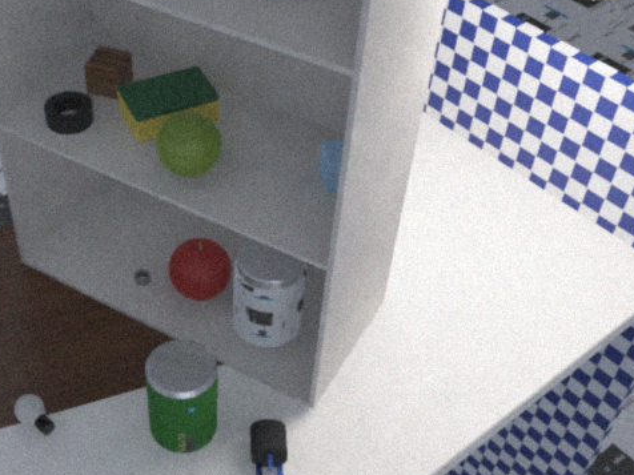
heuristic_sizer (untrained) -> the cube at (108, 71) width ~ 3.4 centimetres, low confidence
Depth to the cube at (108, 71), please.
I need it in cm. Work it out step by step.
True size ≈ 5.7 cm
Endpoints: (84, 67), (132, 77)
Size in the image = √((132 - 84)² + (77 - 67)²) = 49 px
Focal length ≈ 950 px
Depth = focal length · true size / size in the image = 950 · 5.7 / 49 = 110.5 cm
